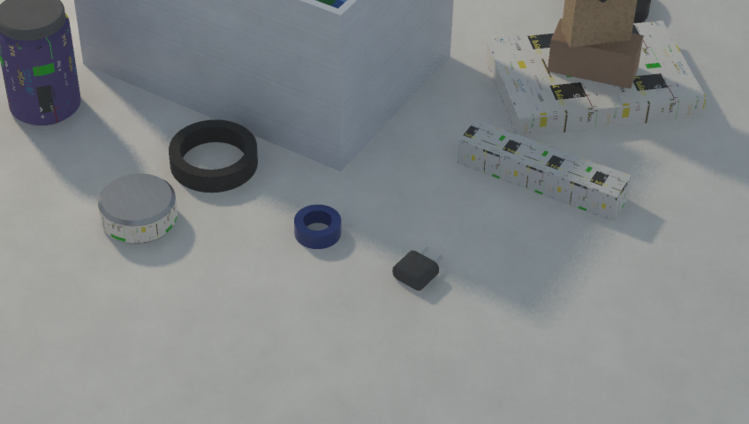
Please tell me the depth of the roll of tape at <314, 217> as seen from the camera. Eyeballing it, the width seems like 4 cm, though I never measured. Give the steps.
True span ≈ 5.0 cm
Edge pixels: (294, 226), (340, 226)
Span in pixels = 340 − 294 = 46 px
Focal length ≈ 1510 px
Distance = focal length × true span / span in pixels = 1510 × 5.0 / 46 = 164.1 cm
